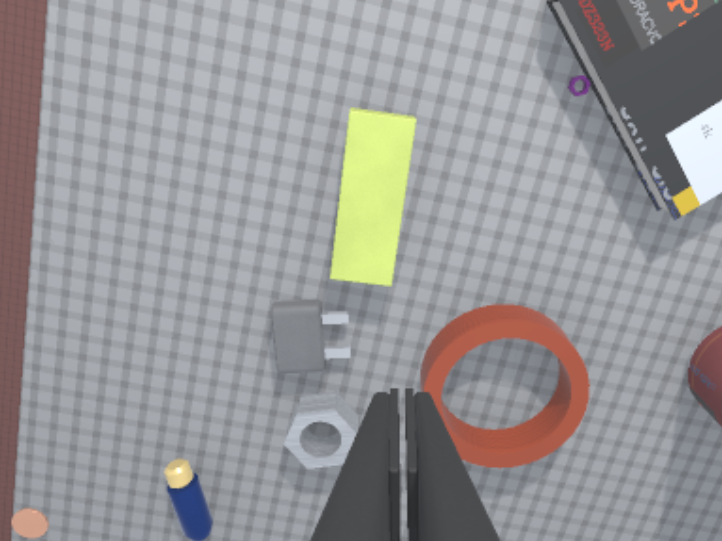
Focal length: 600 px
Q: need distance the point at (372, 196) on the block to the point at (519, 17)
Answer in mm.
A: I'd say 119 mm.
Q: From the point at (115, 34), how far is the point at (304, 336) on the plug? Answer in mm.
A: That's roughly 185 mm.
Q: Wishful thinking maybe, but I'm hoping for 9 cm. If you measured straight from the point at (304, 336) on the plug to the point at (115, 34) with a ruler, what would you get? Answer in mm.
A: ~185 mm
